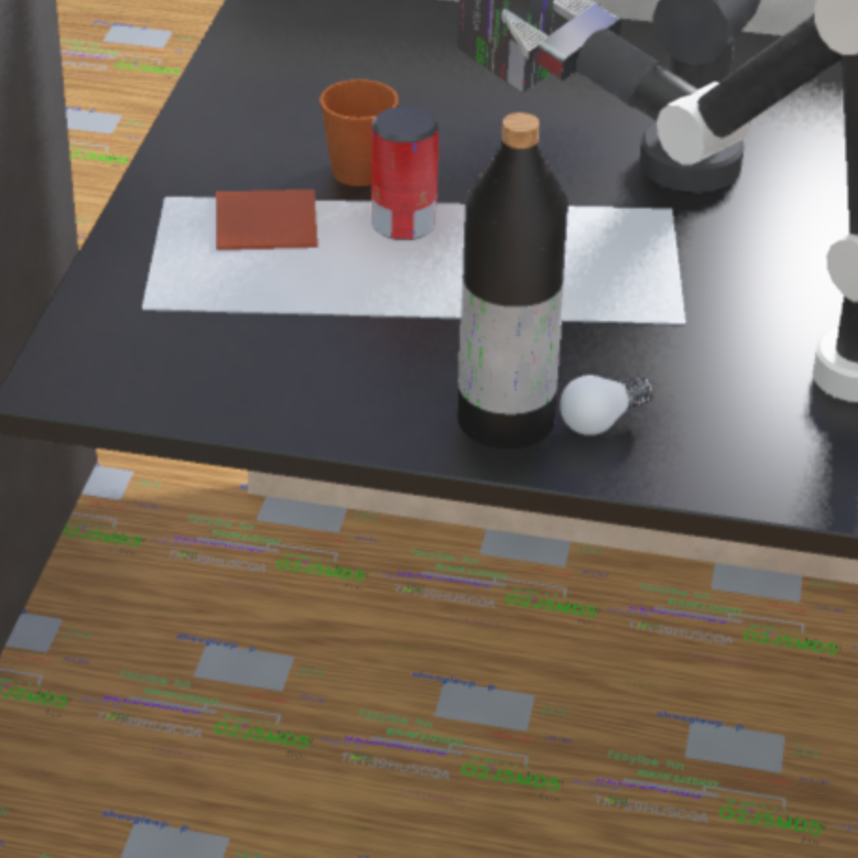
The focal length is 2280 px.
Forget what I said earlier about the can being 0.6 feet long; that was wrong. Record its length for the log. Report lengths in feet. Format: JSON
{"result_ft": 0.4}
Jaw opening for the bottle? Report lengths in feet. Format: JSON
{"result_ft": 0.3}
